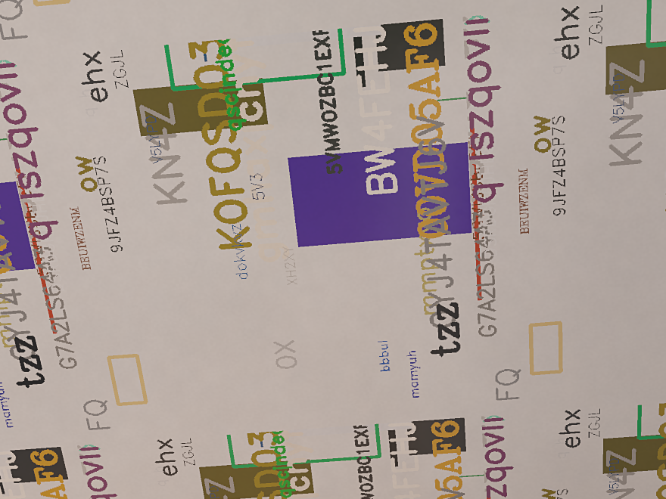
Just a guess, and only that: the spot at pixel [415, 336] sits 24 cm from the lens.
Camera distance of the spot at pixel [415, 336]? About 26.5 cm from the camera.
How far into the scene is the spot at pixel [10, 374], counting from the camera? It's roughly 26.9 cm from the lens.
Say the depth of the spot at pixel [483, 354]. 26.7 cm, roughly.
